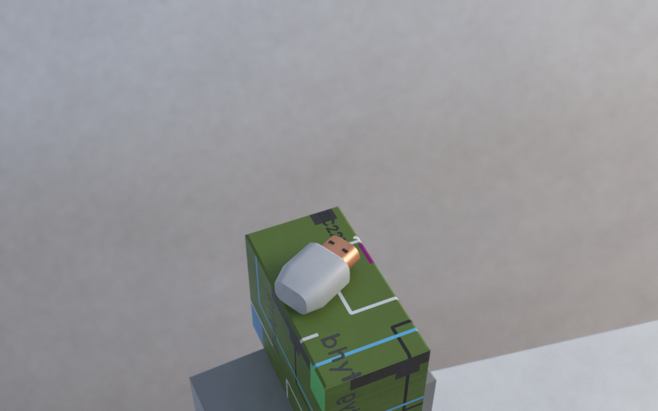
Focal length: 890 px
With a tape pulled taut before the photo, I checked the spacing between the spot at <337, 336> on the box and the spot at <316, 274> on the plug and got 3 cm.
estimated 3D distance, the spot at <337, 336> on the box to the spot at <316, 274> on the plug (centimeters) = 3
